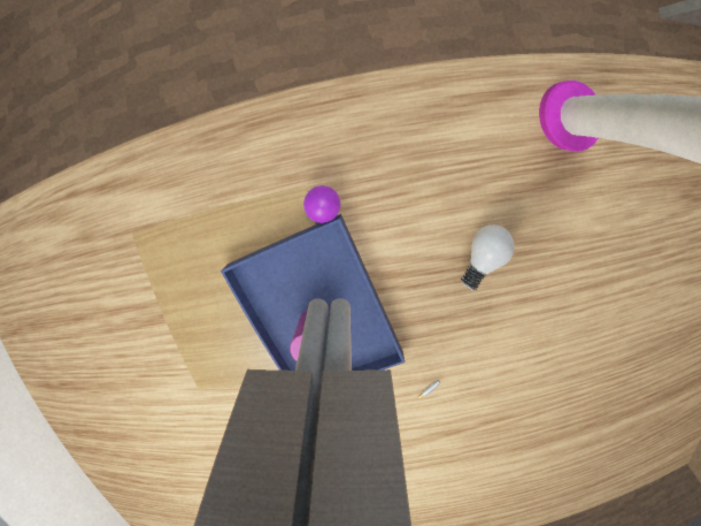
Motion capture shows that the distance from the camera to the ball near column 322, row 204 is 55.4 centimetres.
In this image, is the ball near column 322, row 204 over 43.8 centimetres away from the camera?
Yes.
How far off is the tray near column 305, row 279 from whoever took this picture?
Roughly 65.6 centimetres.
